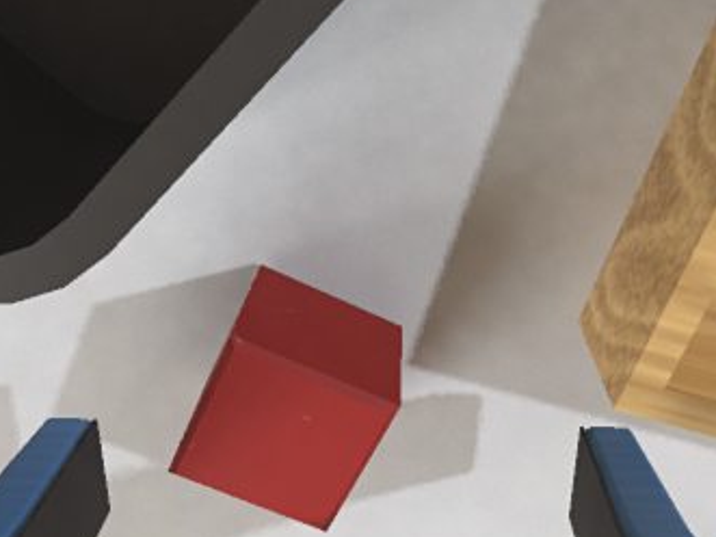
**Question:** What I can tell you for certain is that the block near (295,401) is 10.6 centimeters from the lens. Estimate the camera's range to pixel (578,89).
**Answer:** That's 11.1 centimeters.

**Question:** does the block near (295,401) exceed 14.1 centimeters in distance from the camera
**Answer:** nope

